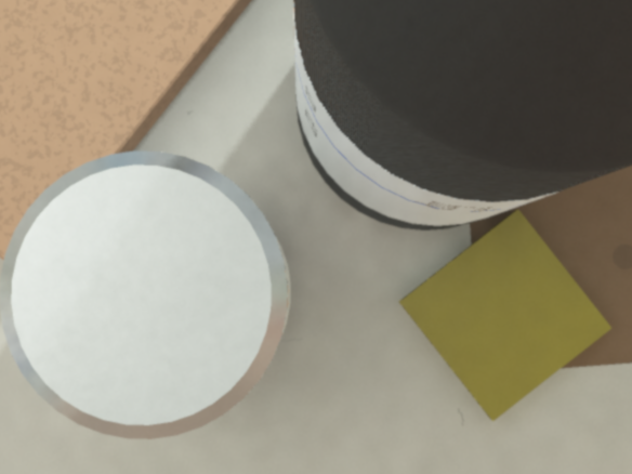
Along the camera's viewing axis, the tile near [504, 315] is 43.3 cm out.
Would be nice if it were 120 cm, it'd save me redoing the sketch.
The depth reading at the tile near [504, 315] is 43.3 cm.
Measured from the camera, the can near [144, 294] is 32.9 cm away.
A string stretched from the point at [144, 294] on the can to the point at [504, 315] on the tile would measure 14.9 cm.
